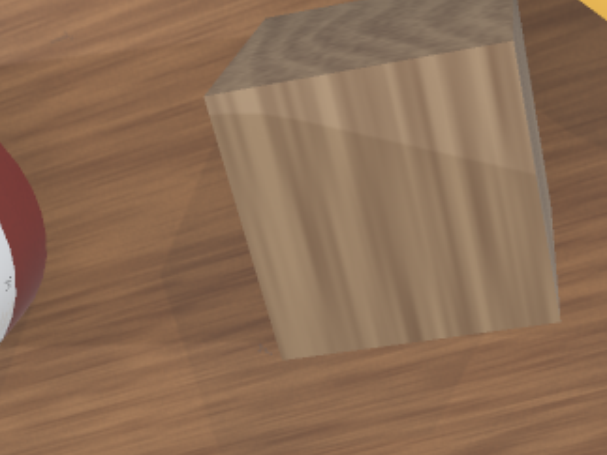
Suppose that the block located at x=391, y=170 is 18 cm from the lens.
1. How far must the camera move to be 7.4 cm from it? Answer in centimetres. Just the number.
10.6
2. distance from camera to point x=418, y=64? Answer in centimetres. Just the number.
17.2
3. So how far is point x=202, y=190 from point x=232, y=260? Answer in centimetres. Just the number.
1.8
